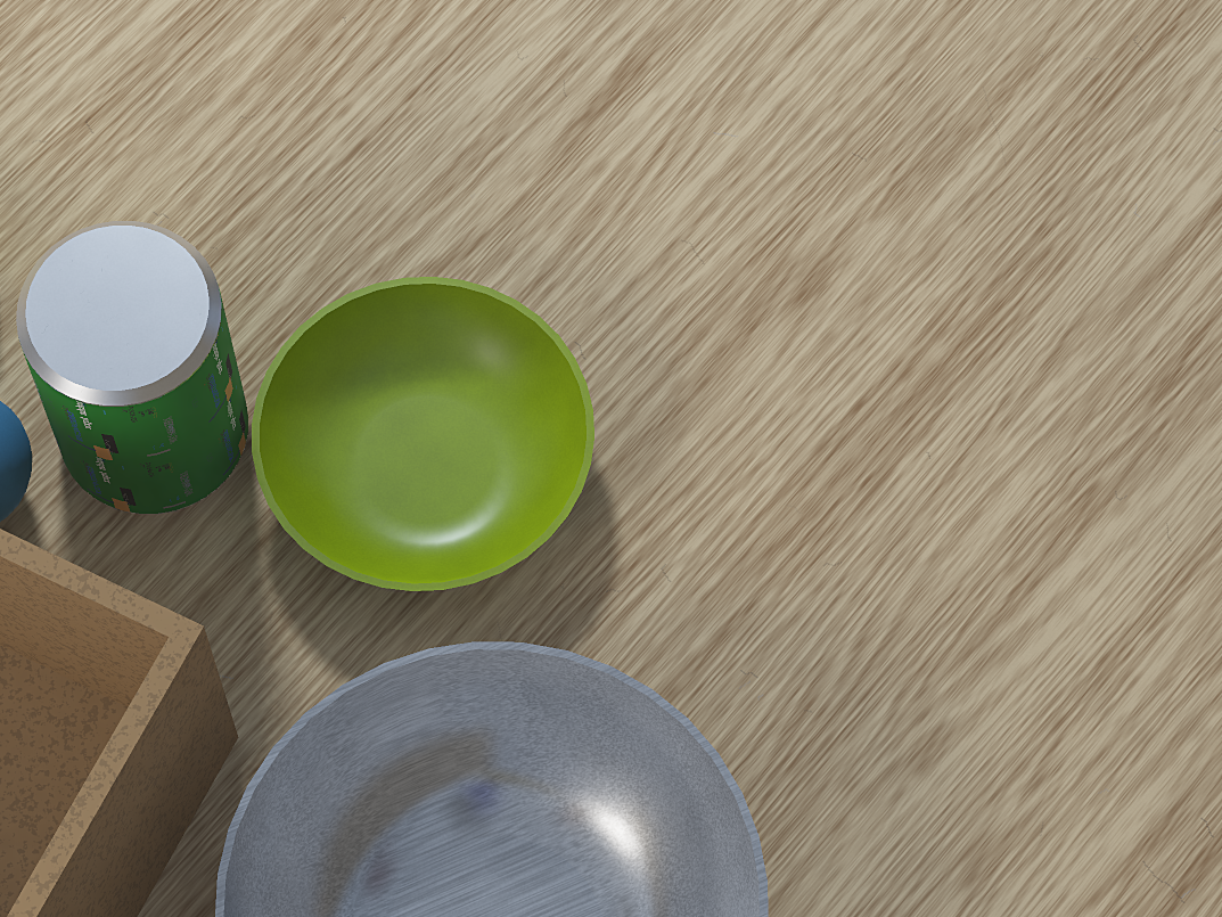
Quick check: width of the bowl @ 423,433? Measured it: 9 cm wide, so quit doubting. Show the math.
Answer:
Real span = 9.0 cm (given)
No estimate is needed, so the answer is 9.0 cm.
